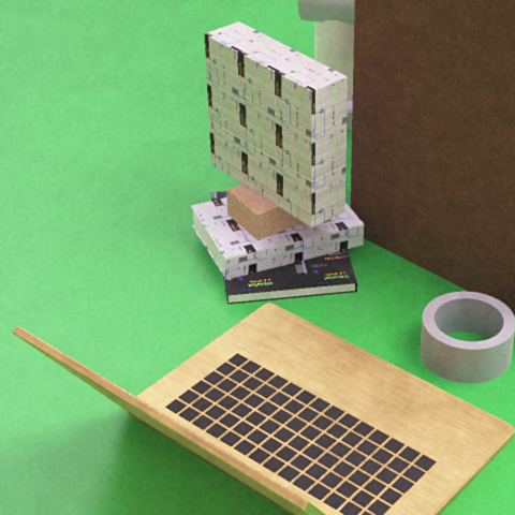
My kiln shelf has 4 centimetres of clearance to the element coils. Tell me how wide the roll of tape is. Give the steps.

Distance ≈ 129.1 cm
Opposite edges: (421, 331), (512, 343)
Size in pixels = √((512 − 421)² + (343 − 331)²) = 92 px
Focal length ≈ 1200 px
Physical size = distance × size in pixels ÷ focal length = 129.1 × 92 ÷ 1200 = 9.9 cm
